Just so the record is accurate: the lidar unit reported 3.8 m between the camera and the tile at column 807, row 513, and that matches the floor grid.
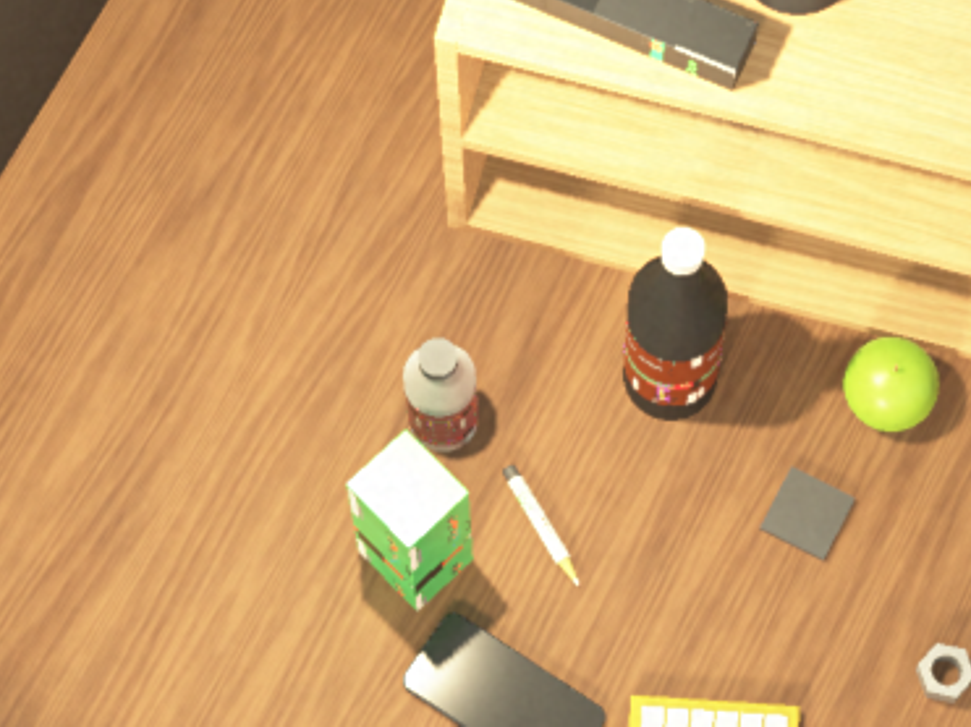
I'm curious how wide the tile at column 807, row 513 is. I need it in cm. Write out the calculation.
Depth ~ 380.0 cm (as stated)
Edges: (774, 497), (838, 529)
Size in the image = sqrt((838 - 774)**2 + (529 - 497)**2) = 72 px
Focal length ~ 3640 px
Real size = depth * size in the image / focal length = 380.0 * 72 / 3640 = 7.5 cm
